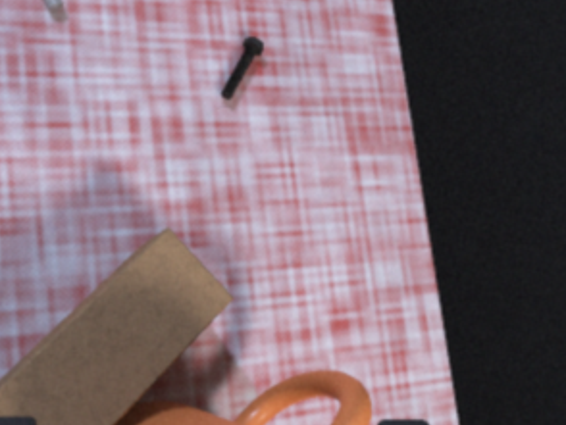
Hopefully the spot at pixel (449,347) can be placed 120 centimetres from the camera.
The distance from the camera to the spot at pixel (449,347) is 82 centimetres.
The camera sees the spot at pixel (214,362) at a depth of 27 centimetres.
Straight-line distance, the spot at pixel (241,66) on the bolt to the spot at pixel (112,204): 9 centimetres.
